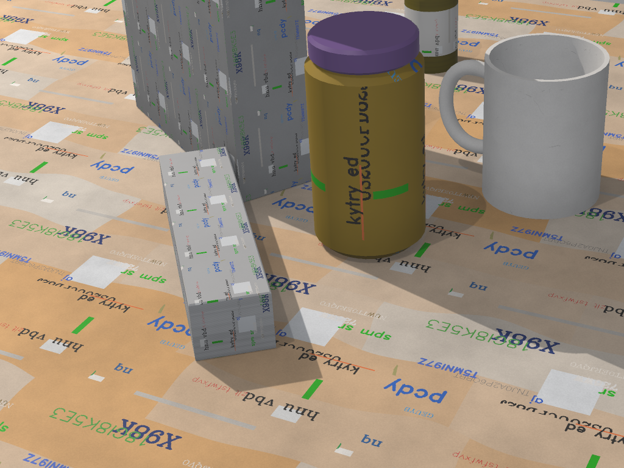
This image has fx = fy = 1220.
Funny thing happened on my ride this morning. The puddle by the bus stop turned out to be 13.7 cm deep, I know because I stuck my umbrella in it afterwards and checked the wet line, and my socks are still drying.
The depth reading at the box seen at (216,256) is 70.2 cm.
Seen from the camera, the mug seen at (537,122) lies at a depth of 75.7 cm.
